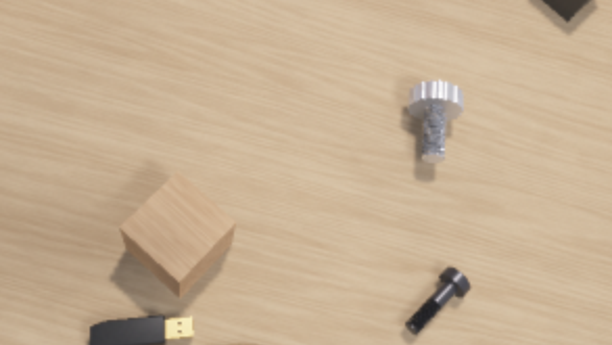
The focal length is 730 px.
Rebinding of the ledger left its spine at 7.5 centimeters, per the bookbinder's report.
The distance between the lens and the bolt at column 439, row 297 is 35.1 centimeters.
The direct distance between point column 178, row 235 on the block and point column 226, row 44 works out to 12.3 centimeters.
